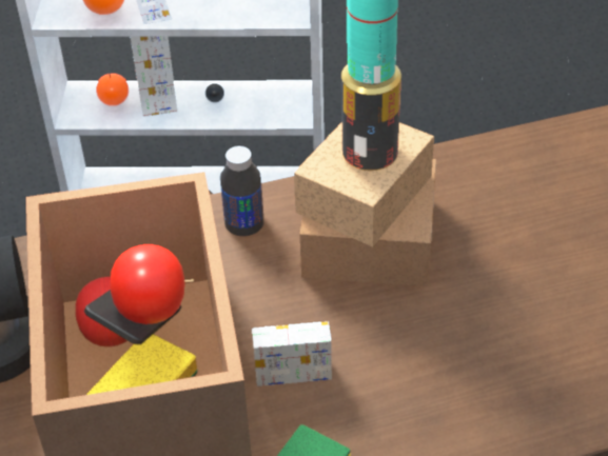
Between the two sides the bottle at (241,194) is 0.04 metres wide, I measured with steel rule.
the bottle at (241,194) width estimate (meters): 0.04
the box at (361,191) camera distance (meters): 1.11
